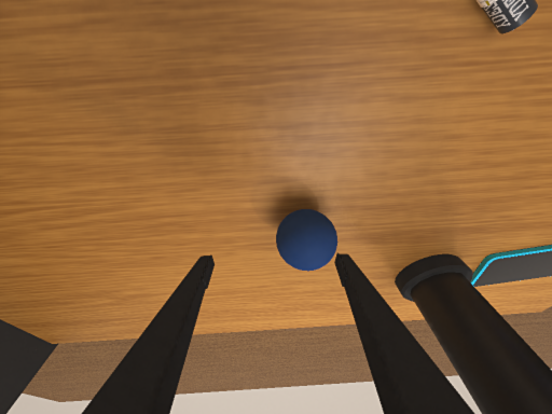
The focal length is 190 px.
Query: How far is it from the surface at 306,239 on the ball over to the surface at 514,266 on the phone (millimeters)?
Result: About 324 millimeters
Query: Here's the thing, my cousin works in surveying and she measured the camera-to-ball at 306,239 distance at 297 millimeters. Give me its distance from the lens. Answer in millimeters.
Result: 297 millimeters
